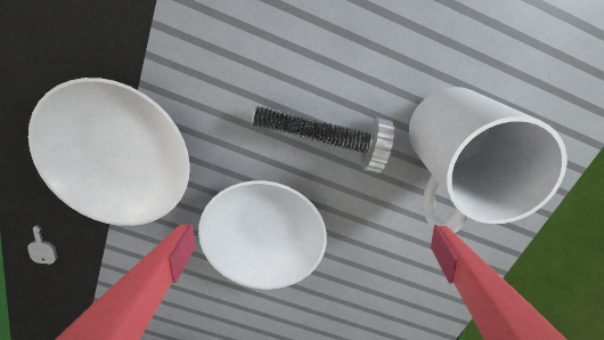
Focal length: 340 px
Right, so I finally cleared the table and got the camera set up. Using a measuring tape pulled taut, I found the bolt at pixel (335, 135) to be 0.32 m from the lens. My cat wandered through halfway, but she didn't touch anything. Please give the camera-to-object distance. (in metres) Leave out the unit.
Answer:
0.32
